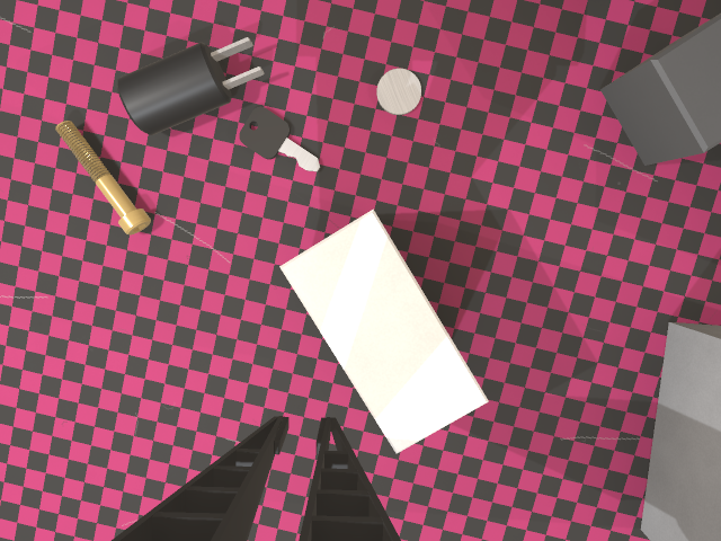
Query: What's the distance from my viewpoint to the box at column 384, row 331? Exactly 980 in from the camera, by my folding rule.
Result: Roughly 6 in. The 980 in figure must have the wrong number or unit.
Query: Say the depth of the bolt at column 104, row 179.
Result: about 8 in
